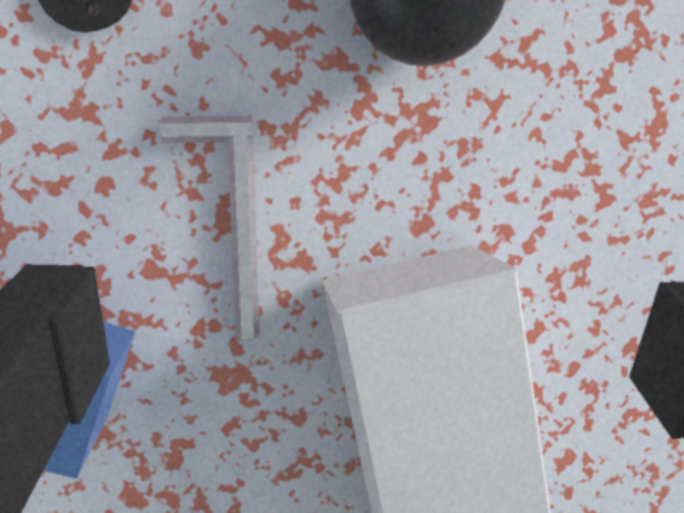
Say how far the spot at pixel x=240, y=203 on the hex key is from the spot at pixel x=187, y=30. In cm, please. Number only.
5.3
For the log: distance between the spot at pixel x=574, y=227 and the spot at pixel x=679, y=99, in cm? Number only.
5.3
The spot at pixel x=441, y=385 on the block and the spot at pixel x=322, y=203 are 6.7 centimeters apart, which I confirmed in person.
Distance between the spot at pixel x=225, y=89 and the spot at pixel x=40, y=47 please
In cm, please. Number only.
5.4
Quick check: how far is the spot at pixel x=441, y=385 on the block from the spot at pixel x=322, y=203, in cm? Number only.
6.7
